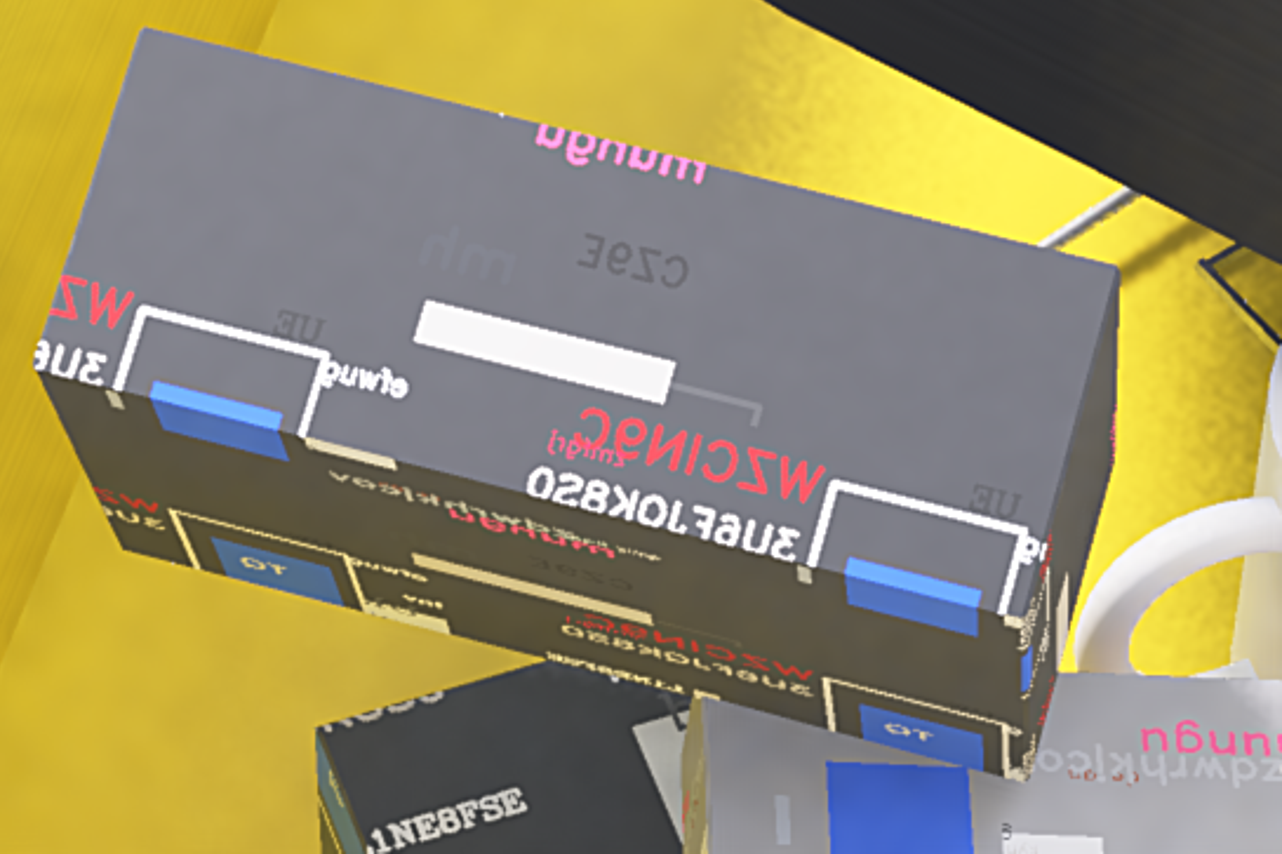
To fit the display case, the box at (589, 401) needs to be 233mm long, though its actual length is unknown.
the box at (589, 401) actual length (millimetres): 185
